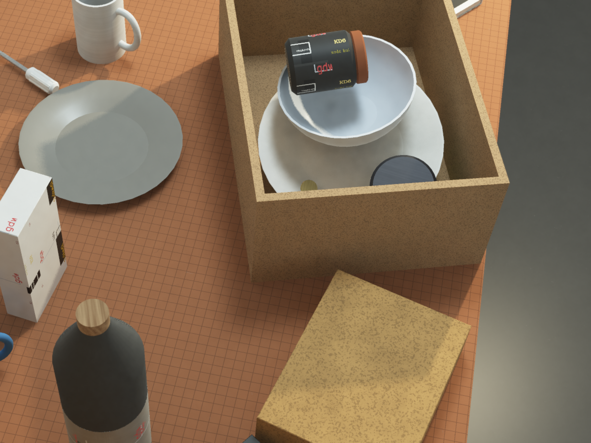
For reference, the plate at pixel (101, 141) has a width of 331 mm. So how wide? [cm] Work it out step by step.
Real size = 33.1 cm (as stated)
There's nothing to calculate: the width is 33.1 cm.
